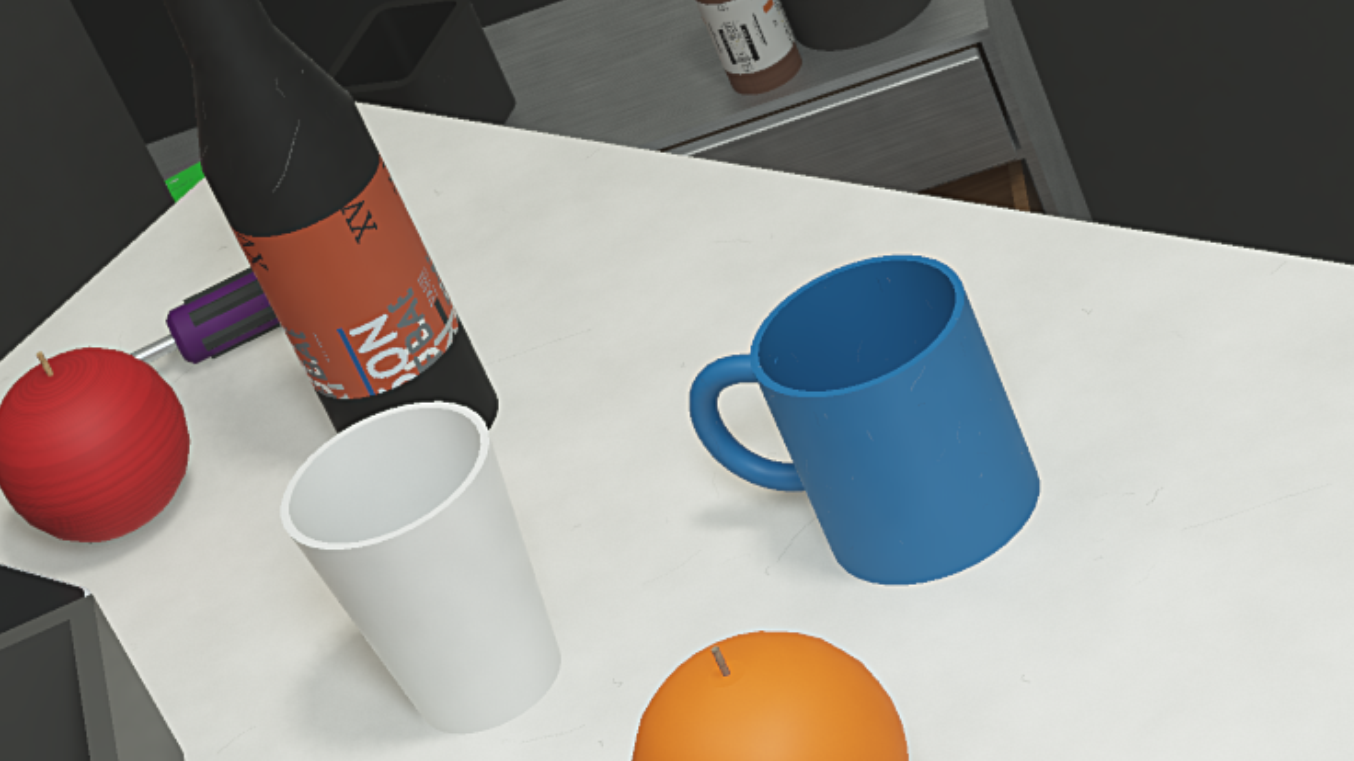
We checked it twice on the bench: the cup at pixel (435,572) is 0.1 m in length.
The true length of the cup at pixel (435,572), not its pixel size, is 0.1 m.
